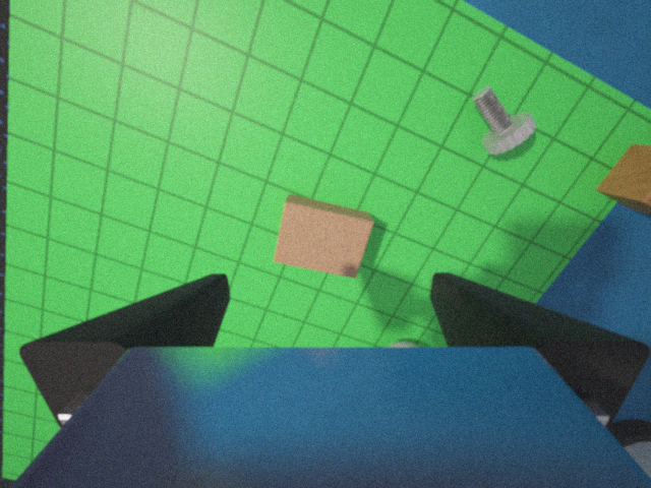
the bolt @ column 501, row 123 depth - 0.18 m.
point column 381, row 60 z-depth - 0.18 m.
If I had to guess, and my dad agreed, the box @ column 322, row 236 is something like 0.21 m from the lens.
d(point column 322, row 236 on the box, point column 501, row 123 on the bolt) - 0.13 m.
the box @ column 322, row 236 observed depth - 0.2 m.
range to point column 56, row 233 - 0.22 m.
